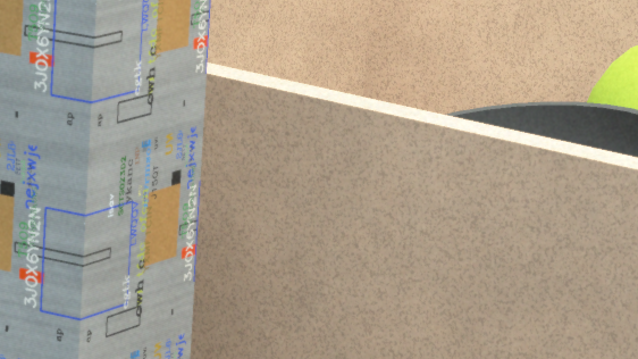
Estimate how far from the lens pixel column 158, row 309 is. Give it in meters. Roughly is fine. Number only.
1.03
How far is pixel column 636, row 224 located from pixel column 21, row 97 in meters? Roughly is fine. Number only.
0.17
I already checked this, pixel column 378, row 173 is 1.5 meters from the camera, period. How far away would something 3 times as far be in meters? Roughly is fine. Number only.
4.5
